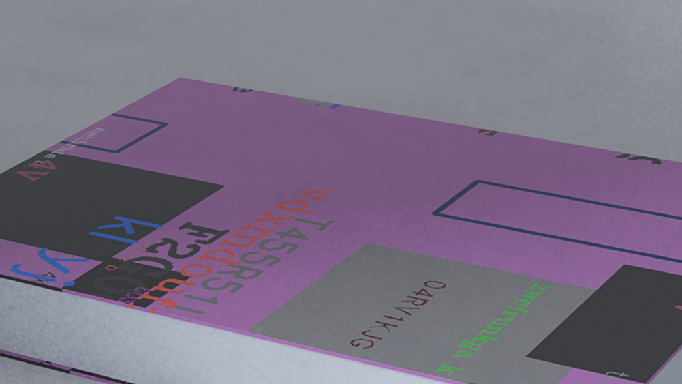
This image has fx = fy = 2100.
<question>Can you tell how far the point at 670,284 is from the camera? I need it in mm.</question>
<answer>485 millimeters</answer>
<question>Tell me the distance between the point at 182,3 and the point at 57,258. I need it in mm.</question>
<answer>279 millimeters</answer>
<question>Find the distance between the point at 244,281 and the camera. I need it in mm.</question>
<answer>495 millimeters</answer>
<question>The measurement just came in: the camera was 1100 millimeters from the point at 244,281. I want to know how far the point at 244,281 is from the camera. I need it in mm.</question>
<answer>1100 millimeters</answer>
